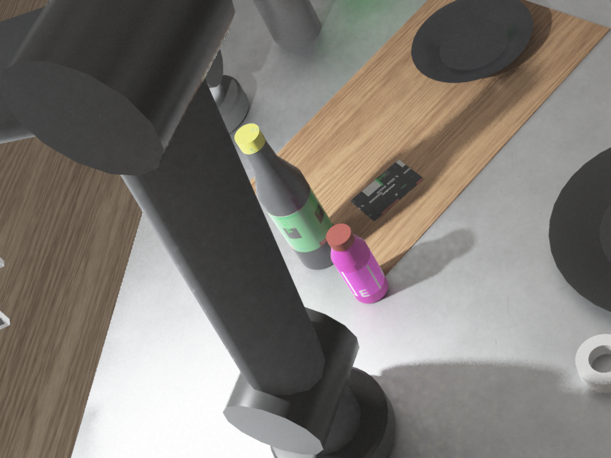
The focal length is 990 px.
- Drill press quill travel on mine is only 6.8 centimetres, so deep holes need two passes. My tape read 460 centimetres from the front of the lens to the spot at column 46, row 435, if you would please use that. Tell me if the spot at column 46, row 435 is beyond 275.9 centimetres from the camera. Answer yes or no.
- yes
